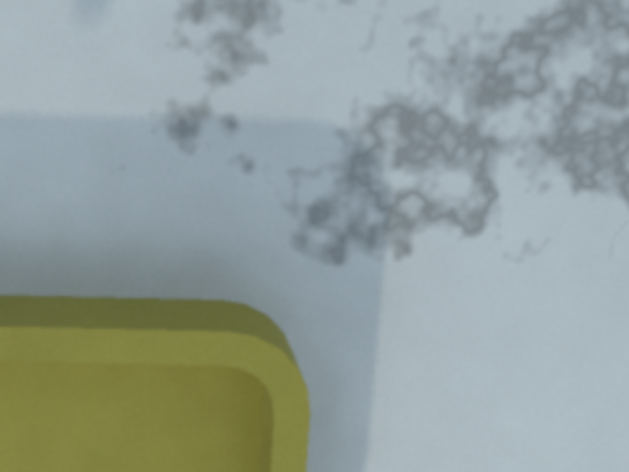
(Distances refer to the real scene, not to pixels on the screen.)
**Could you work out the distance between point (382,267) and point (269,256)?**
2.5 centimetres

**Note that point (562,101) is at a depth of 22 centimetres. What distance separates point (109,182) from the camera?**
20.7 centimetres

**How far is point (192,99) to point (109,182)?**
2.7 centimetres

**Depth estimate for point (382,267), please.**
22.3 centimetres

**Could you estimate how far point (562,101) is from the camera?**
22 centimetres

